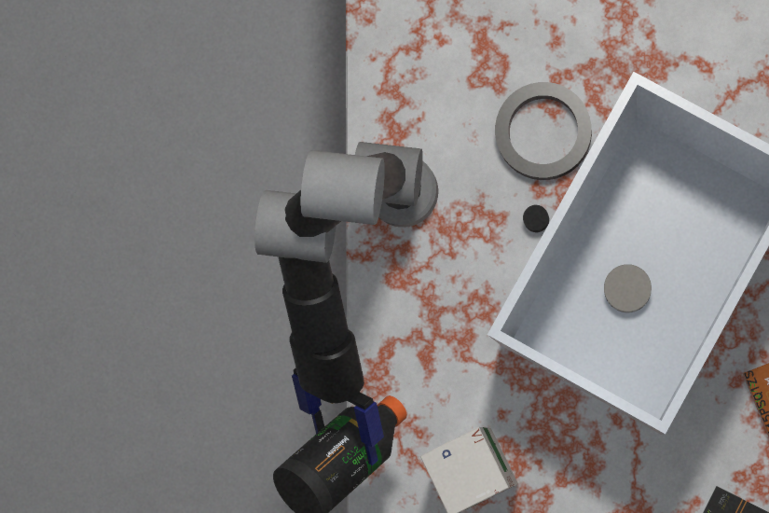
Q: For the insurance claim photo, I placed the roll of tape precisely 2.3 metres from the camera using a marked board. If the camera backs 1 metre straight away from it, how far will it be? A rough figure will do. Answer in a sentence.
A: That would be 3.3 metres.
